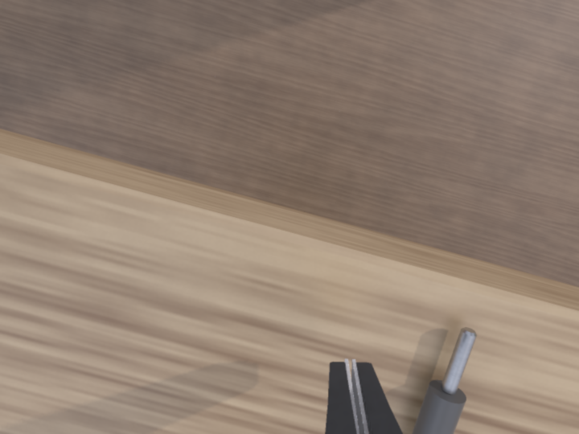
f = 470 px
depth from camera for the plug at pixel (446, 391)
0.12 metres.
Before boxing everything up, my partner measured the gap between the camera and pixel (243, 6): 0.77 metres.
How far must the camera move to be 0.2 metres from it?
0.57 metres.
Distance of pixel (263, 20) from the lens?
0.774 metres.
